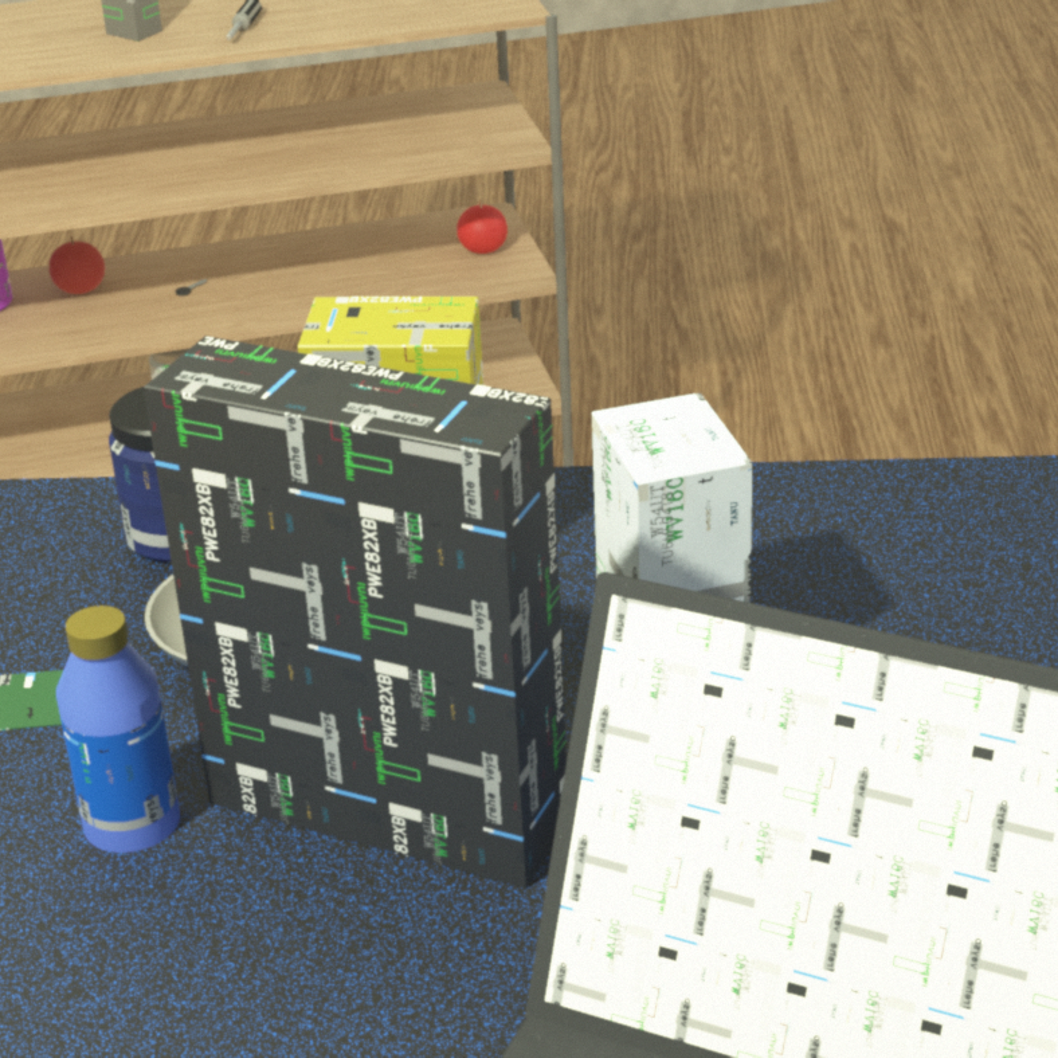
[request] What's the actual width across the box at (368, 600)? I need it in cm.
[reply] about 20.2 centimetres
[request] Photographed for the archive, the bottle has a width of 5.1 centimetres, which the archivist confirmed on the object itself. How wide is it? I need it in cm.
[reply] 5.1 centimetres
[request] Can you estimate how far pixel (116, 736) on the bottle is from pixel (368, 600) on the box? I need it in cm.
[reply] about 16.3 centimetres
